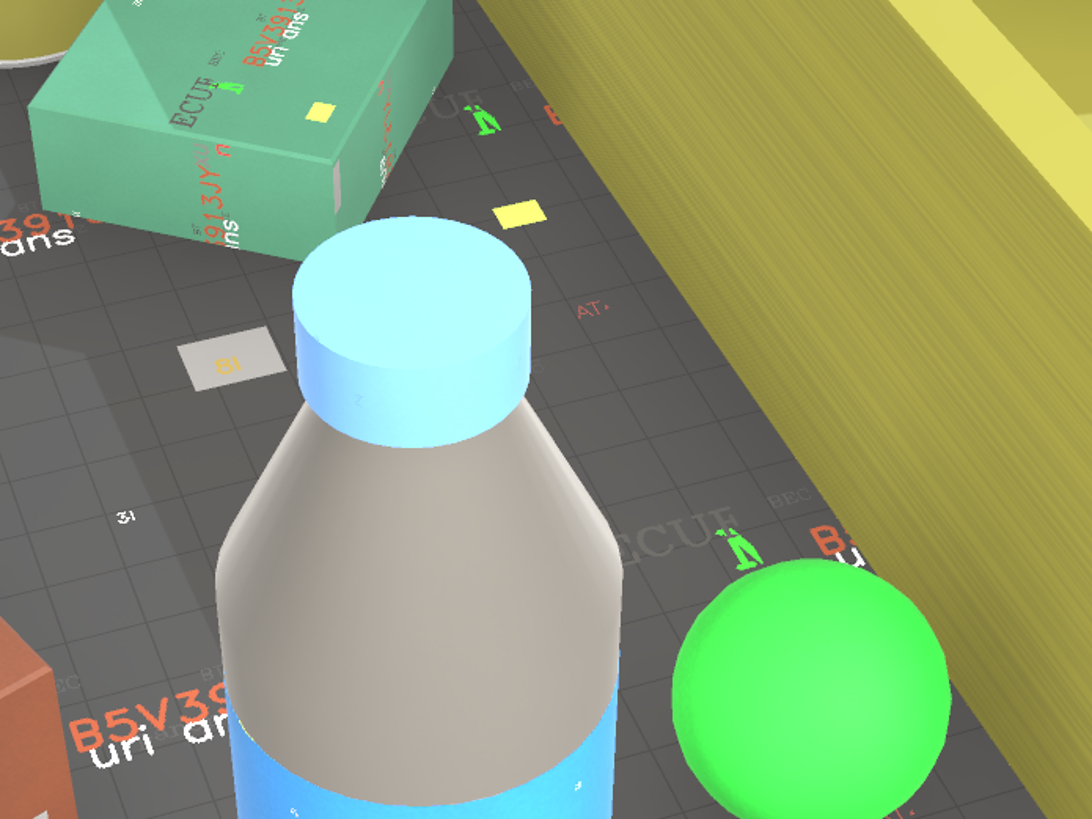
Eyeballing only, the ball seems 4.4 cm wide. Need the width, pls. I'd estimate 4.8 cm.
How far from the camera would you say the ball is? Depth: 46.3 cm.
